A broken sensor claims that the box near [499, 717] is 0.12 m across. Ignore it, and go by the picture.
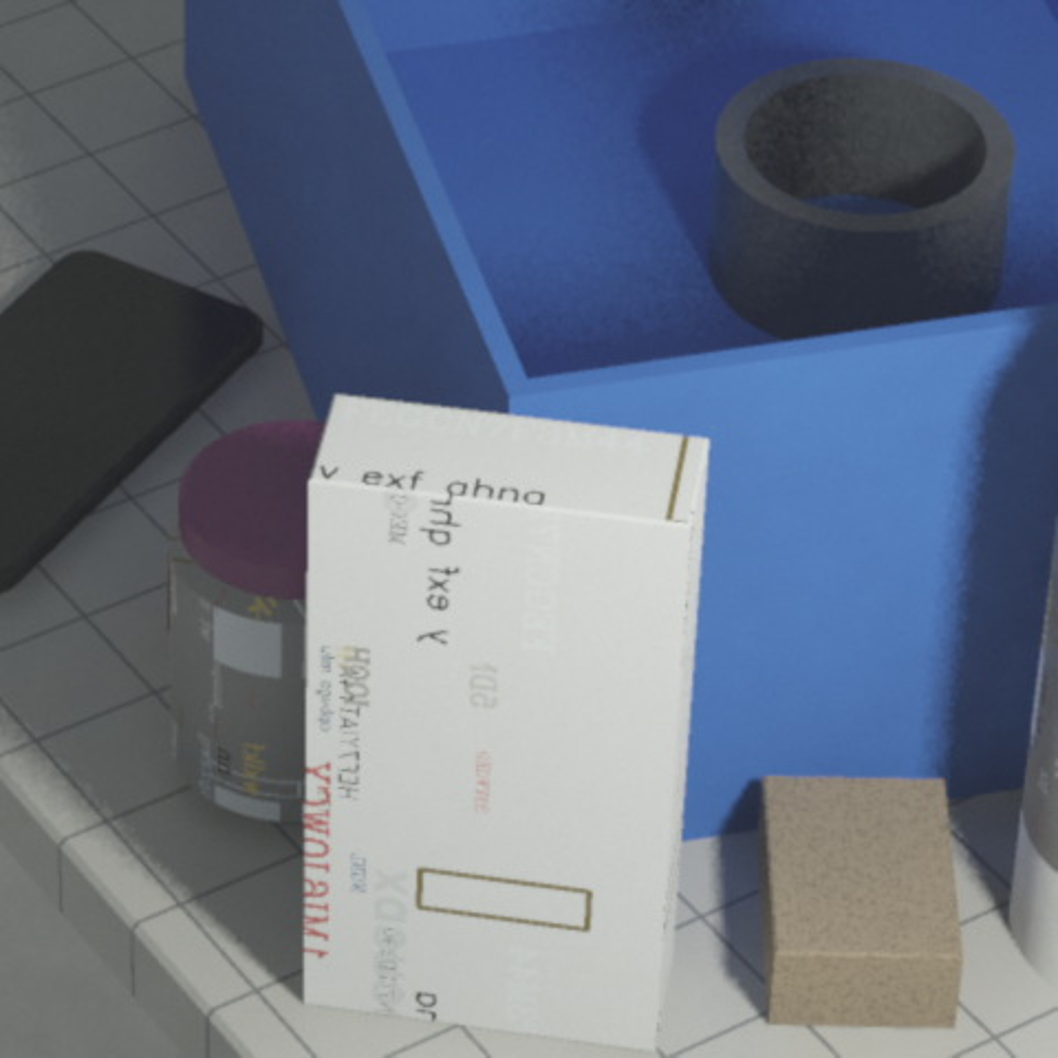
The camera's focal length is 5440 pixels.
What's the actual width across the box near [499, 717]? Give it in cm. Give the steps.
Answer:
Distance ~ 141.0 cm
Opposite edges: (307, 709), (687, 736)
Span in the image = sqrt((687 - 307)**2 + (736 - 709)**2) = 381 px
Real span = distance * span in the image / focal length = 141.0 * 381 / 5440 = 9.9 cm
